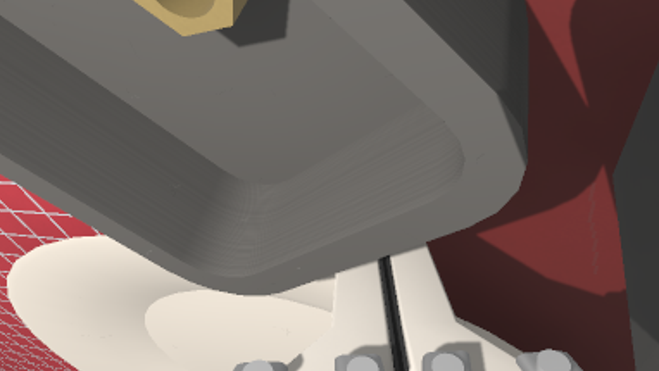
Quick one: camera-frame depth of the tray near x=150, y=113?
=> 11.5 centimetres
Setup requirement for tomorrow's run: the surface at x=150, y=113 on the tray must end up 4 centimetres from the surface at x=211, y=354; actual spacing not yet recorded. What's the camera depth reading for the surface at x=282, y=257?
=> 10.2 centimetres
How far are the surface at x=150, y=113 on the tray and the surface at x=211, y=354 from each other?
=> 13.8 centimetres
